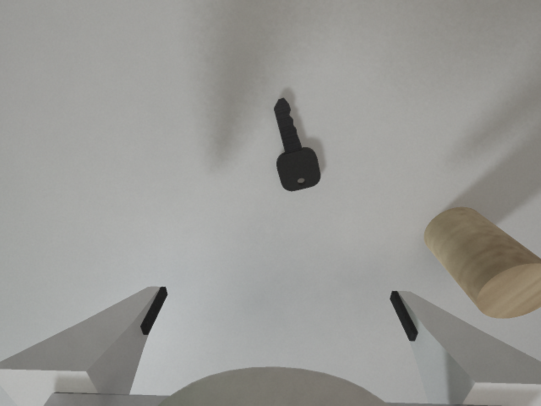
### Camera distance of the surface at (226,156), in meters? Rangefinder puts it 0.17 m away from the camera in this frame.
0.17 m.

